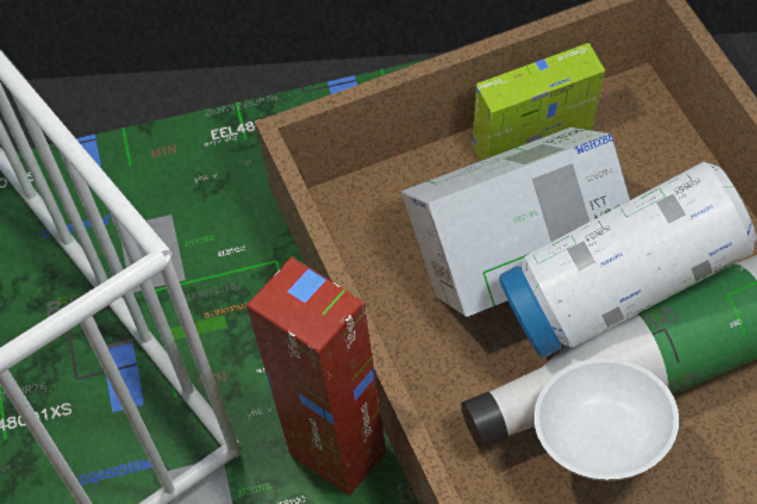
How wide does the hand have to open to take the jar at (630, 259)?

roughly 2.3 inches

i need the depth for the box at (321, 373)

roughly 27.4 inches

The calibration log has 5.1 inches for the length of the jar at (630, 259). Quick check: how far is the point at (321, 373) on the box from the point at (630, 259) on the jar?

roughly 7 inches

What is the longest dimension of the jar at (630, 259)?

5.1 inches

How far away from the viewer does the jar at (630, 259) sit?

roughly 27.9 inches

